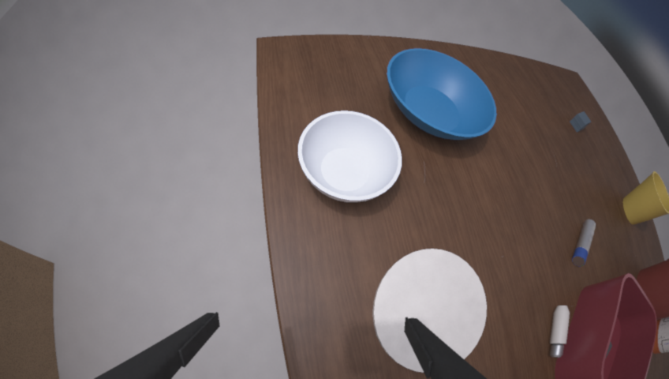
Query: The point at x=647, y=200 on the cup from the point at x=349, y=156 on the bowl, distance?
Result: 46.9 centimetres
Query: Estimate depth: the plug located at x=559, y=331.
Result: 19.6 centimetres
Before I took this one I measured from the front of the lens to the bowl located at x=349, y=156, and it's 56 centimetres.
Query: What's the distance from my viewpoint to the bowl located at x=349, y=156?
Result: 56 centimetres
